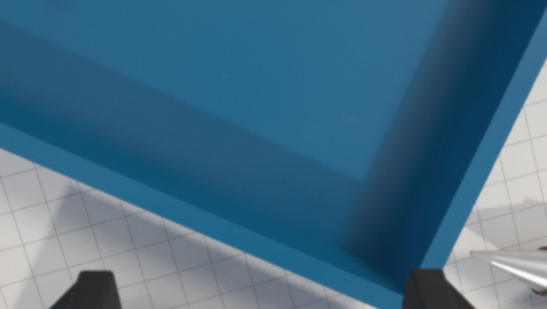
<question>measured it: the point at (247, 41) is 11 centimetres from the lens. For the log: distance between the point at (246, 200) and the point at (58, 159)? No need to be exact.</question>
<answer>~4 centimetres</answer>
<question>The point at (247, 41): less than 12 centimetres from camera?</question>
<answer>Yes</answer>
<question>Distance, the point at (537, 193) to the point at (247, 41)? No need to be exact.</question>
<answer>~8 centimetres</answer>
